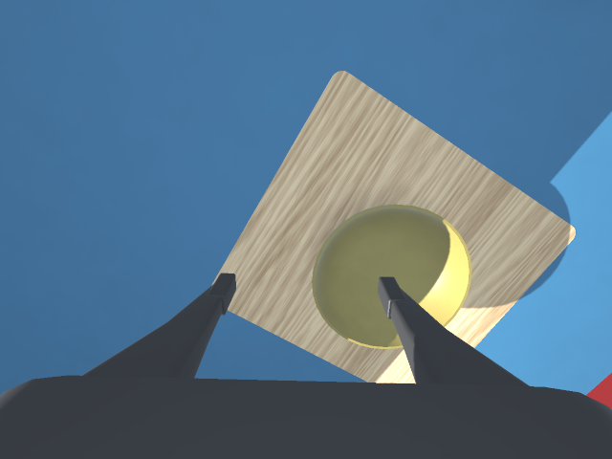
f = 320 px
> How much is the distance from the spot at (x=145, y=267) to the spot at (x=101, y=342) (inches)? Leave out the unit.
5.5
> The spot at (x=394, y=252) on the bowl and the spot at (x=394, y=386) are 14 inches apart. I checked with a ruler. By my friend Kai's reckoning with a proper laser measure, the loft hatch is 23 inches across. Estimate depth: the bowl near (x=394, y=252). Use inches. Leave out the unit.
16.3
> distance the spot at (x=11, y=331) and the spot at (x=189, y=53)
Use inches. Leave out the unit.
17.9
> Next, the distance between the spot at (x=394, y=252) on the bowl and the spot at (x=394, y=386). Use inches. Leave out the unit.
14
